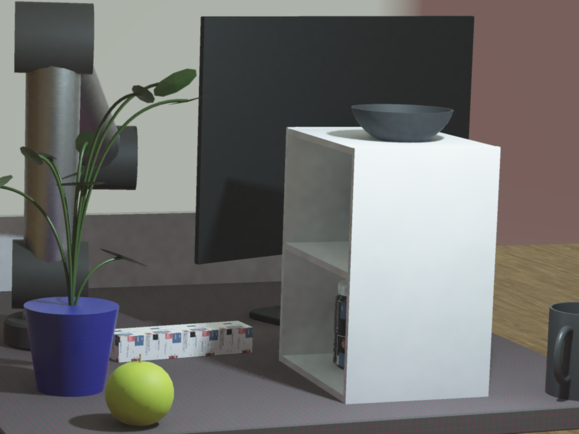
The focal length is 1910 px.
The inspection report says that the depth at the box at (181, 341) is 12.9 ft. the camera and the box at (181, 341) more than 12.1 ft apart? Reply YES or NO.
YES
